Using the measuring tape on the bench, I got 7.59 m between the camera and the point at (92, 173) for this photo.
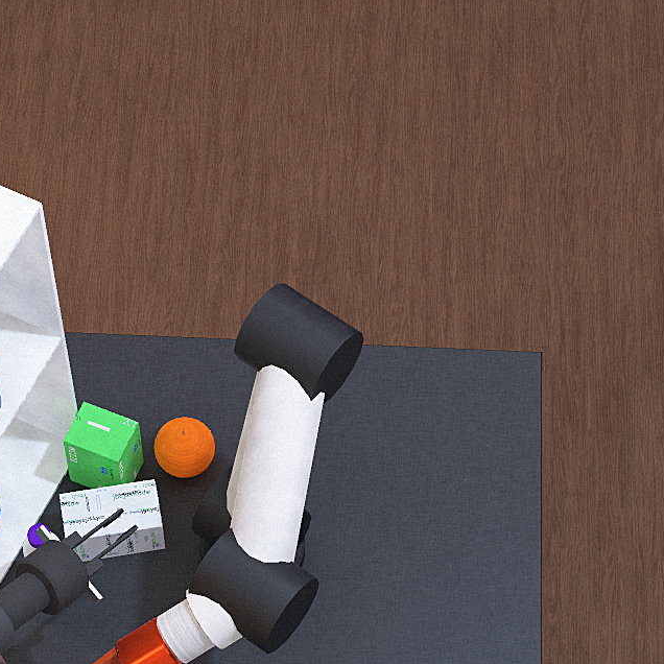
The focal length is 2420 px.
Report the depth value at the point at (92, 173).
The point at (92, 173) sits 7.59 m from the camera.
